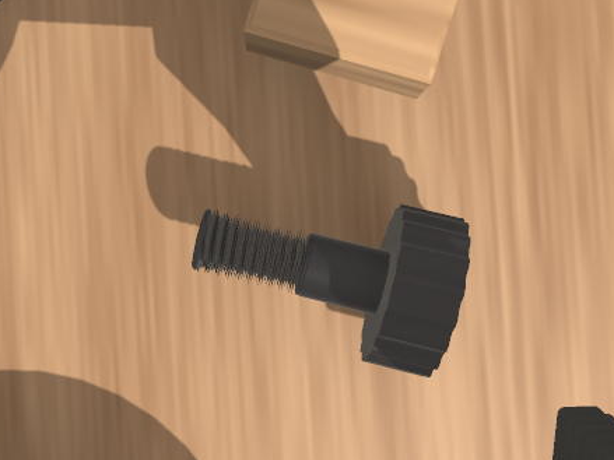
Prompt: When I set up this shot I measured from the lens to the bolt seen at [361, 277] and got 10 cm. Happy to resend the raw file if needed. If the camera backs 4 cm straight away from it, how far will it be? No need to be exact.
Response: 14 cm.

